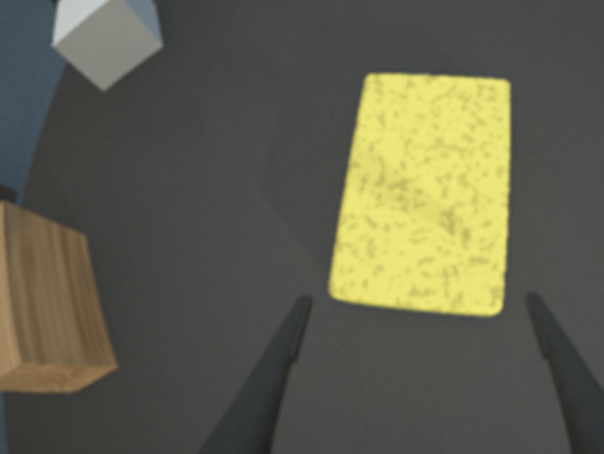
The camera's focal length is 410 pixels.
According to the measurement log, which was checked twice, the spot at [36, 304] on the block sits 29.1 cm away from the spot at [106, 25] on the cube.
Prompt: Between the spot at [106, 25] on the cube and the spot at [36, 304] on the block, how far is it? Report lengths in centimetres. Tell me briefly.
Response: Based on your figure, 29.1 cm.

